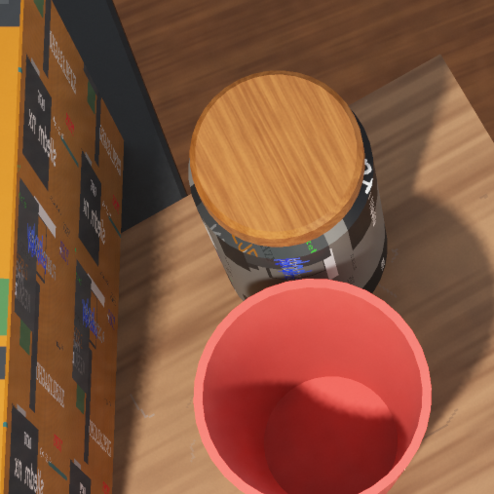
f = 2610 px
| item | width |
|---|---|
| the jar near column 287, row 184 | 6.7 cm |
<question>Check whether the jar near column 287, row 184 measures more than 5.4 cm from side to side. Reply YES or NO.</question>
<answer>YES.</answer>
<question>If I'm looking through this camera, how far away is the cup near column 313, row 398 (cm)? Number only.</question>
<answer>107.3</answer>
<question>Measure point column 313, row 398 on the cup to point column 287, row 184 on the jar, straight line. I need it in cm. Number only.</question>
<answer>15.8</answer>
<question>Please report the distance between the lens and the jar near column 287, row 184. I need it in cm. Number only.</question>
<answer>93.5</answer>
